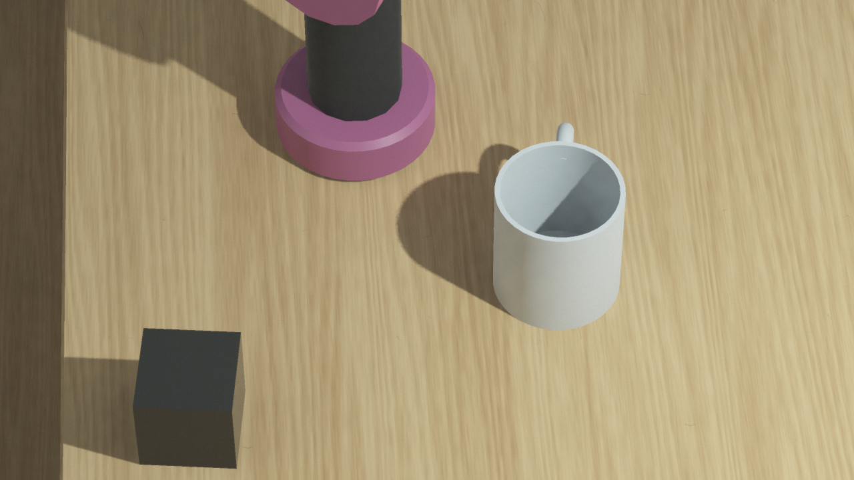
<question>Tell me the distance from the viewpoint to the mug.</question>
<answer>around 197 centimeters</answer>
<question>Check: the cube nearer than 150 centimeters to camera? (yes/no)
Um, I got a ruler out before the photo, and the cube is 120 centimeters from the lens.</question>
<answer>yes</answer>
